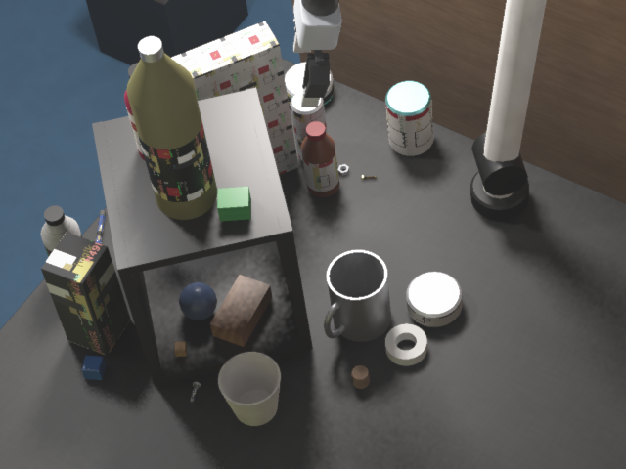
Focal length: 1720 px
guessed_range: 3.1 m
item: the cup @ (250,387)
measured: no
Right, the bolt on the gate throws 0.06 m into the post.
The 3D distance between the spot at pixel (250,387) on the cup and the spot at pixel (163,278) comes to 0.25 m.
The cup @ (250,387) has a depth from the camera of 2.58 m.
